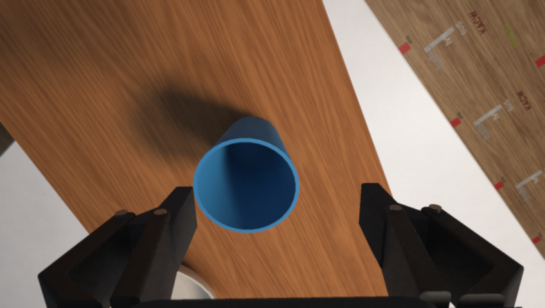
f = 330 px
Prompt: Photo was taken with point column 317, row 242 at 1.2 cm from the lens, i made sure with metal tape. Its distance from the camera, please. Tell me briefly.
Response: About 40.6 cm, going by the photo. Is 1.2 cm a typo?

